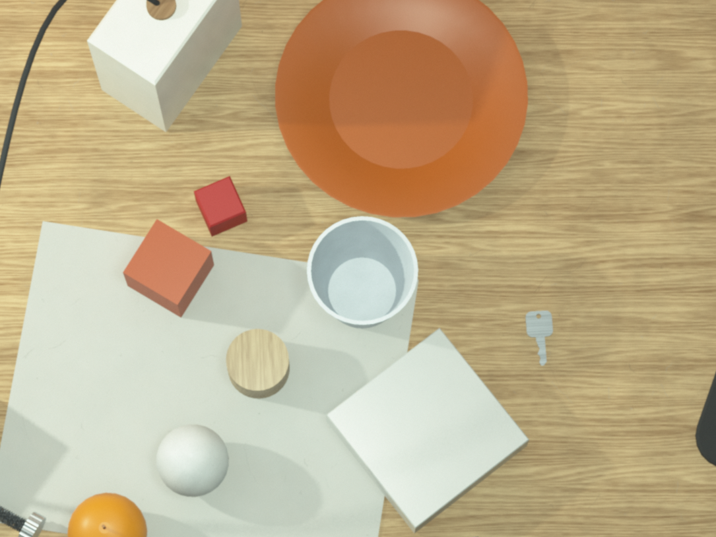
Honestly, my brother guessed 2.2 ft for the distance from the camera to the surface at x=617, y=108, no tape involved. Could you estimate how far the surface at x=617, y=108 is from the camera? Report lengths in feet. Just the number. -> 7.7
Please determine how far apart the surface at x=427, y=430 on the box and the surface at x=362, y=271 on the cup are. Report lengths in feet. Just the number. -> 0.5
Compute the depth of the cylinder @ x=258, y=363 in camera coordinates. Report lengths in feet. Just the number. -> 7.4
